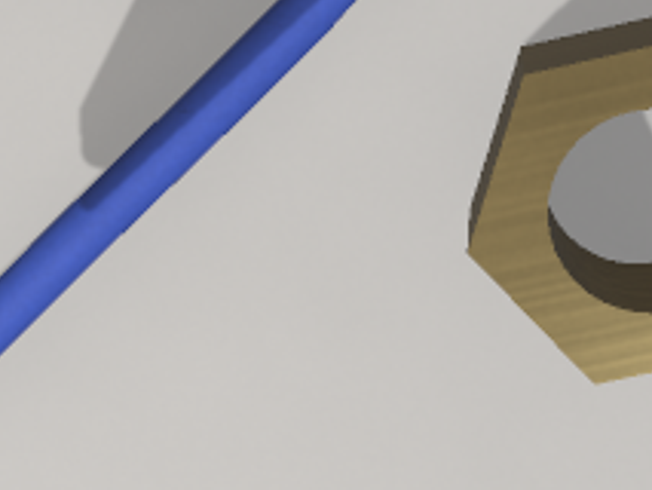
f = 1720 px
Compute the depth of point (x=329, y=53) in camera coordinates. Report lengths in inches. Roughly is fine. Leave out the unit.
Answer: 7
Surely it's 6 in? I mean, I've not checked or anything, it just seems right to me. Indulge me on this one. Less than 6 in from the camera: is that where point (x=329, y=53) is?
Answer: nope
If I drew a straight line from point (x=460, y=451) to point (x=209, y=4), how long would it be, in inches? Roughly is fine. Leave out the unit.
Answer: 2
